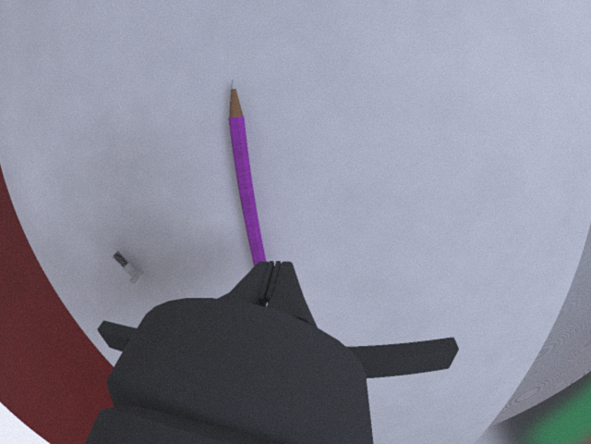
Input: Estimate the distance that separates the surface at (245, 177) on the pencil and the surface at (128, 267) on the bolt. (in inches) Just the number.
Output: 5.2
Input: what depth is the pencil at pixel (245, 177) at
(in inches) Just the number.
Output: 6
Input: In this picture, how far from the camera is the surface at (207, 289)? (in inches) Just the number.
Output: 8
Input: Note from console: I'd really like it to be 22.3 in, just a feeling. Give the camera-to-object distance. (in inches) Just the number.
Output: 8
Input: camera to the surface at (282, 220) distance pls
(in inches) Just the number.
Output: 6.8
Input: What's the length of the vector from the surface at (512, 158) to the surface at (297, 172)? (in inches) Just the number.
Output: 5.8
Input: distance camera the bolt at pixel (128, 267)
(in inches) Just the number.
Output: 7.5
